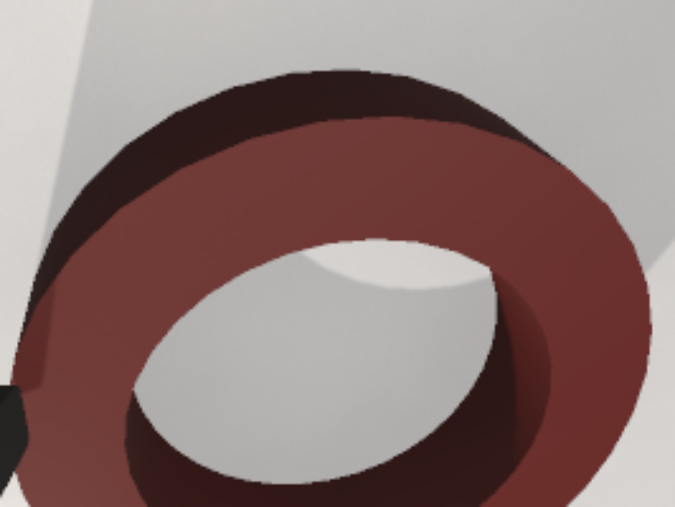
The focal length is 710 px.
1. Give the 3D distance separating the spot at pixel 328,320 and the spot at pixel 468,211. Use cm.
Estimated: 4 cm.
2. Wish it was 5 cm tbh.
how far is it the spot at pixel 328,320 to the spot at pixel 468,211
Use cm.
They're about 4 cm apart.
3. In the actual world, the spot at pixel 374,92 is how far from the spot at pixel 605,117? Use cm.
~5 cm
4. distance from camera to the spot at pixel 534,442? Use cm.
That's 14 cm.
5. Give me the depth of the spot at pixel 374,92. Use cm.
11 cm, roughly.
